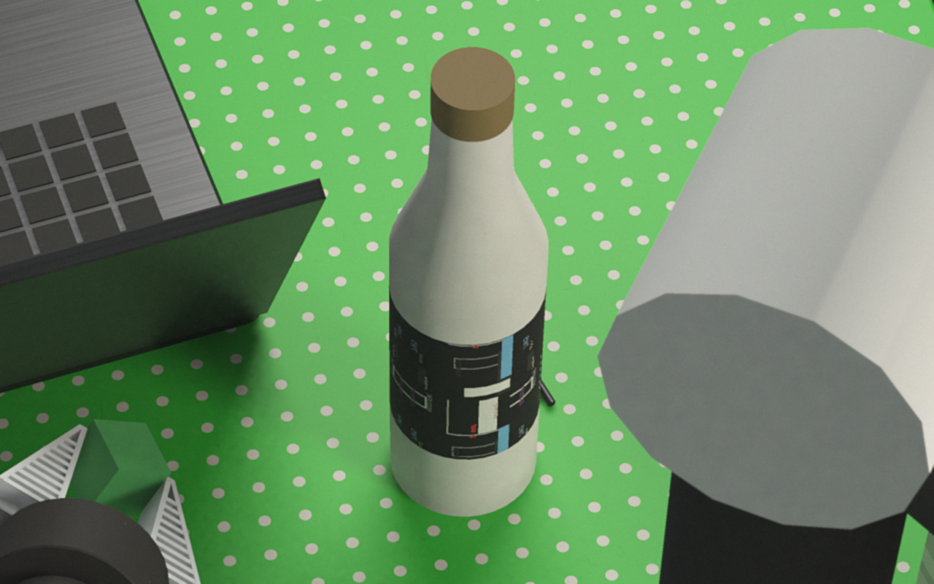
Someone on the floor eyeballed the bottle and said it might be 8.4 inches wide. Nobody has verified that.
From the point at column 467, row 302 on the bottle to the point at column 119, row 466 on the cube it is 5.6 inches.
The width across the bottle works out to 2.3 inches.
